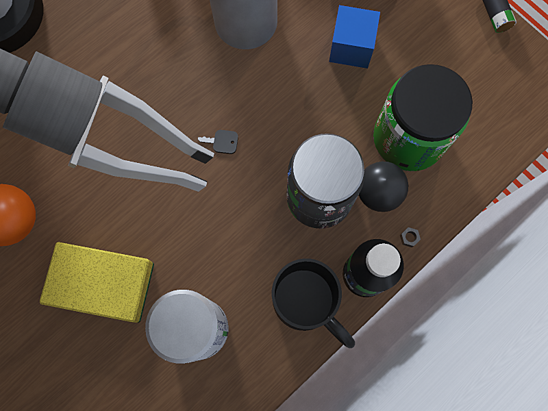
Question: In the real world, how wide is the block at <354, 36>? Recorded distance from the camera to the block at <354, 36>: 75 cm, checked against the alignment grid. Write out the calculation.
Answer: Distance from the camera ≈ 75.0 cm (your figure)
Edges: (334, 33), (374, 40)
Apparent size = √((374 - 334)² + (40 - 33)²) = 41 px
Focal length ≈ 570 px
Real size = distance from the camera · apparent size / focal length = 75.0 · 41 / 570 = 5.4 cm
